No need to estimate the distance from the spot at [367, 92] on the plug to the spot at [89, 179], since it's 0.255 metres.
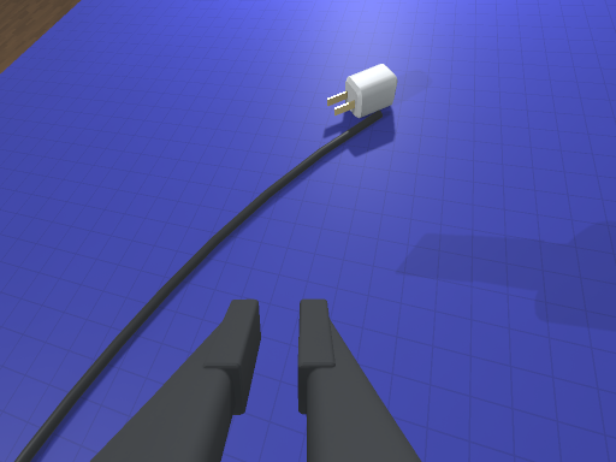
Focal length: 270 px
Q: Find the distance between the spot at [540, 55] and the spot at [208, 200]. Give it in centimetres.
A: 33 cm
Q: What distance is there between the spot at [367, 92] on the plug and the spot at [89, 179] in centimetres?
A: 25.5 cm
